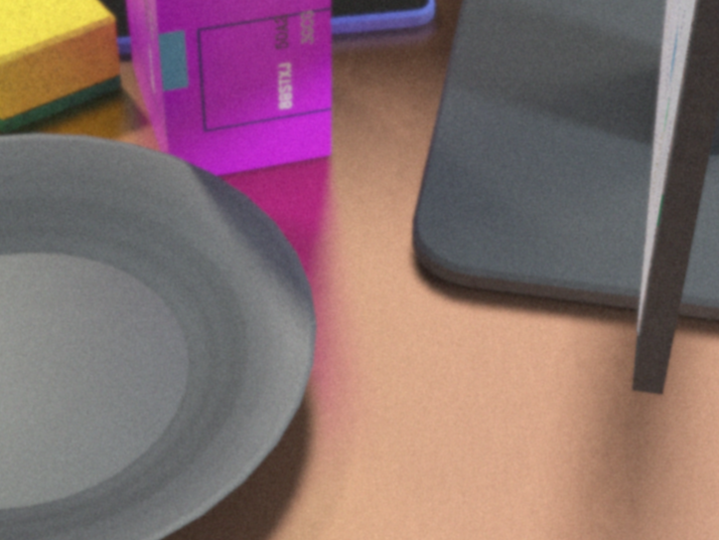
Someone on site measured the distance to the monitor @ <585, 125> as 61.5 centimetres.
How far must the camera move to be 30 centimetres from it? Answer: 31.5 centimetres
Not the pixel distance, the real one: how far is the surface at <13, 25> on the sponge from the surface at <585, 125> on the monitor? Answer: 20.3 centimetres
